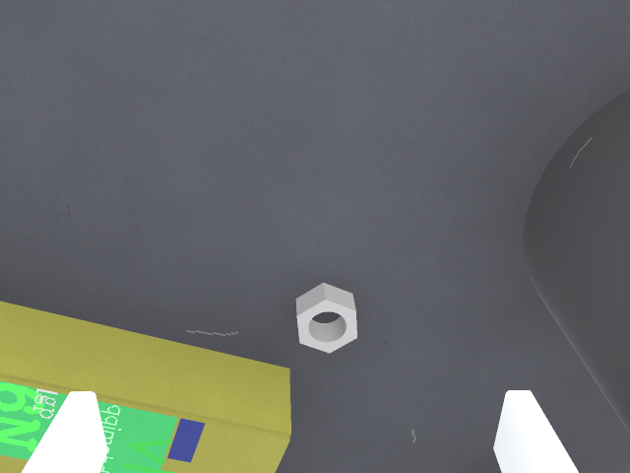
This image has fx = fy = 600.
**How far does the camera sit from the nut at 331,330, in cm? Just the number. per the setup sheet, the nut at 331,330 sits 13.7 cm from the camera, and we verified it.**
13.7

